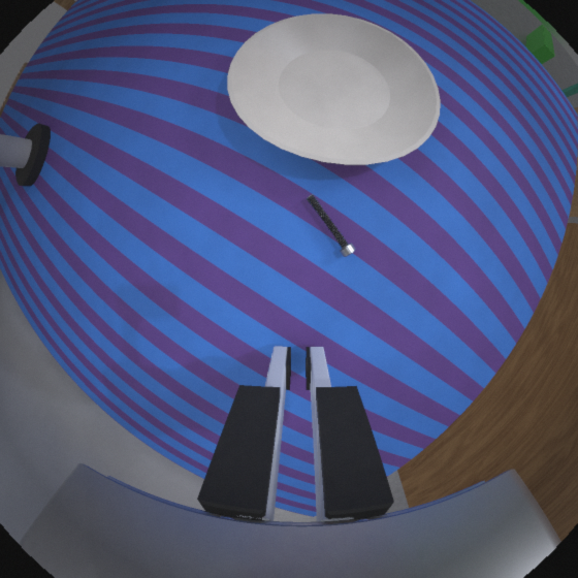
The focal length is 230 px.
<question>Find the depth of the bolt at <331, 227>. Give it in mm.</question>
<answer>Approximately 137 millimeters.</answer>
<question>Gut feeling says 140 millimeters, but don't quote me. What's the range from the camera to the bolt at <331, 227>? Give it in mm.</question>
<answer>Approximately 137 millimeters.</answer>
